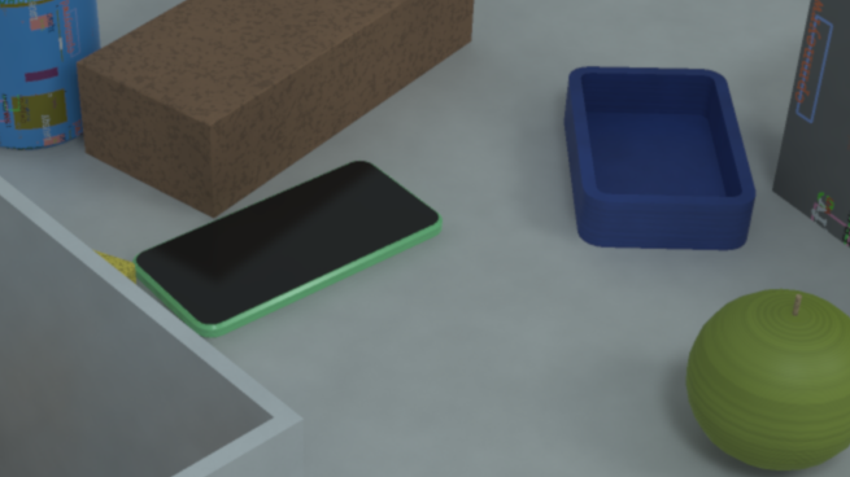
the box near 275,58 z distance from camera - 0.97 metres
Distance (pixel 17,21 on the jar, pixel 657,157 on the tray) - 0.36 metres
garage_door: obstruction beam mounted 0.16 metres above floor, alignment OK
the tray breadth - 0.09 metres
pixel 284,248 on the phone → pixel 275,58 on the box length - 0.11 metres
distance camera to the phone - 0.92 metres
